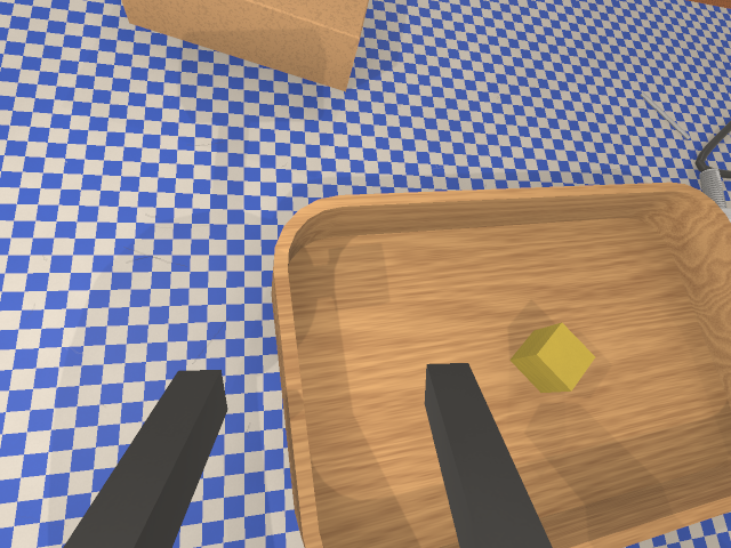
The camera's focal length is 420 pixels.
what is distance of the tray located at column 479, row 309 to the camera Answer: 240 millimetres
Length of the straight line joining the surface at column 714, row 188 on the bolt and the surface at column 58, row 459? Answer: 423 millimetres
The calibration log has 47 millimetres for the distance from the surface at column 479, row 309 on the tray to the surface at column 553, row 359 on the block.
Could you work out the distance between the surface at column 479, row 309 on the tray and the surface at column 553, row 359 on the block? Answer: 47 millimetres
